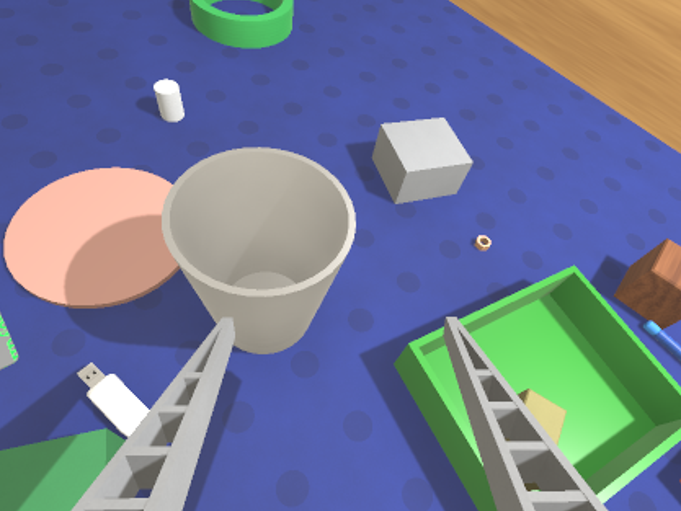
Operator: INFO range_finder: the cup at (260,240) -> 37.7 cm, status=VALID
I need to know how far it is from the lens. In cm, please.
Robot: 37.7 cm.
